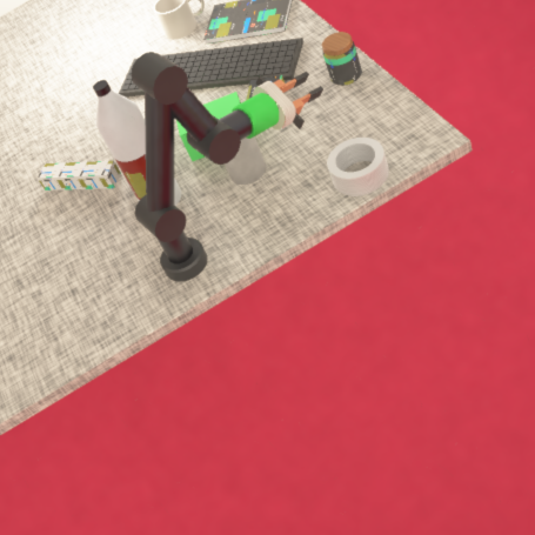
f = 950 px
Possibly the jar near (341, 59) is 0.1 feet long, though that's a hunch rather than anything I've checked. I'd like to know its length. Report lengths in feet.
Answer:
0.4
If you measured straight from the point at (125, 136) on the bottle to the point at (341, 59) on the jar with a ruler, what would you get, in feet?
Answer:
1.6
